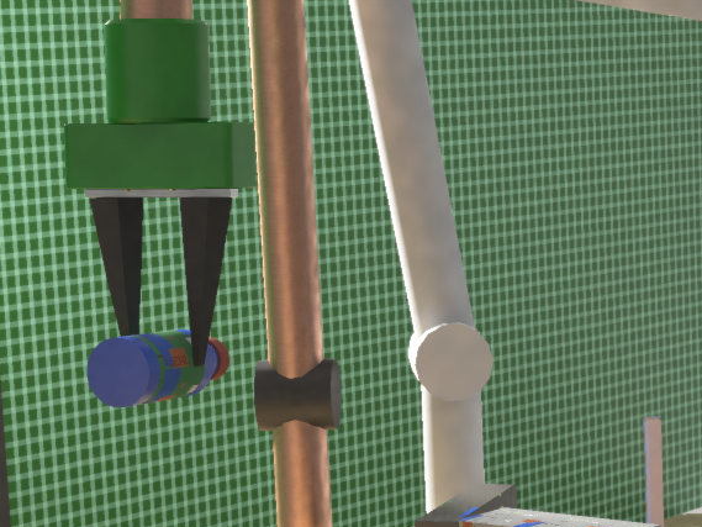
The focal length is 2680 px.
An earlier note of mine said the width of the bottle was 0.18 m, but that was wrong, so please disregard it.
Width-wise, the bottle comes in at 0.04 m.
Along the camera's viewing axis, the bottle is 1.75 m out.
